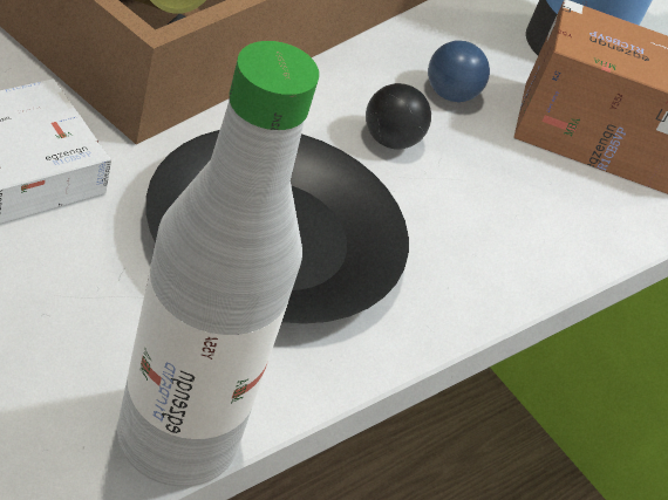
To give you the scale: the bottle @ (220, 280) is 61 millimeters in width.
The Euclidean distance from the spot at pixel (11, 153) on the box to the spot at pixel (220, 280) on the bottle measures 248 millimeters.
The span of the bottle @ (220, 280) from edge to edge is 61 millimeters.
